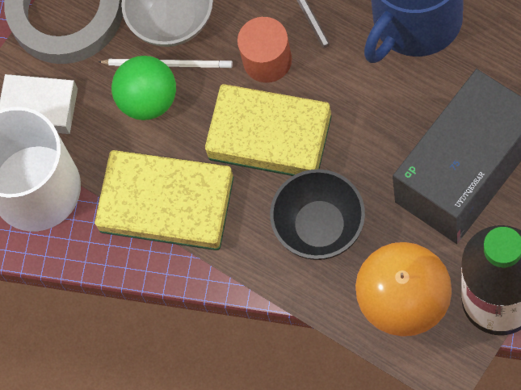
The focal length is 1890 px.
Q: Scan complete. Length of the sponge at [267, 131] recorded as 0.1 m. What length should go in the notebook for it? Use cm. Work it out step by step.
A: Real span ≈ 10.0 cm (as stated)
There's nothing to calculate: the length is 10.0 cm.
